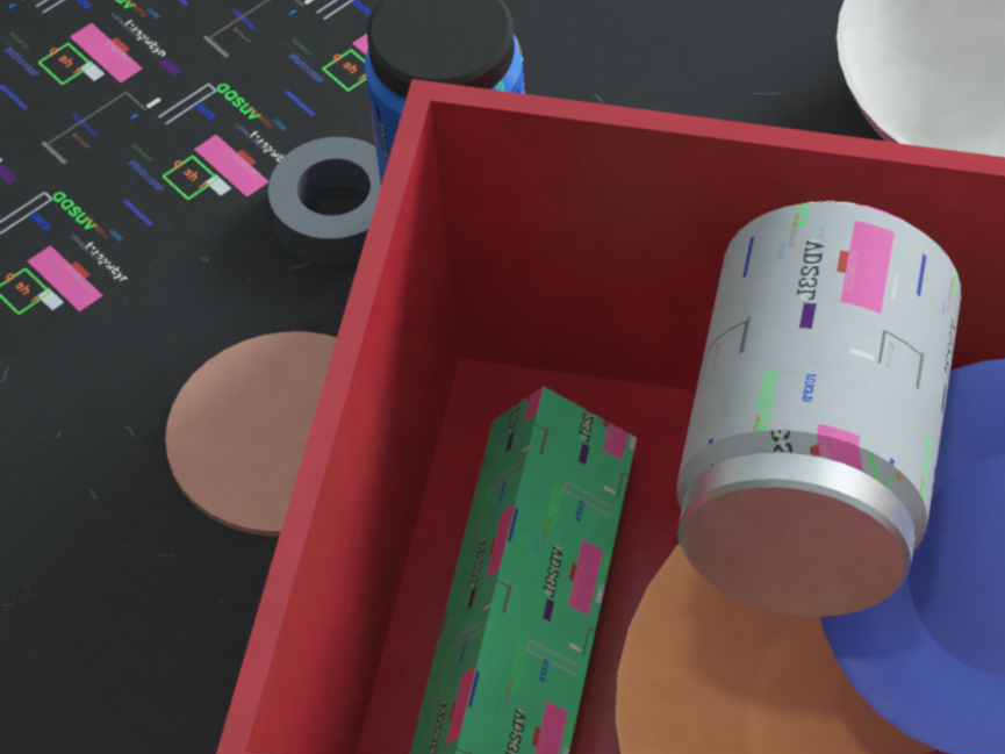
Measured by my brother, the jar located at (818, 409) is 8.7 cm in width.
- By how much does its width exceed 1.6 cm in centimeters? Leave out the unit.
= 7.1
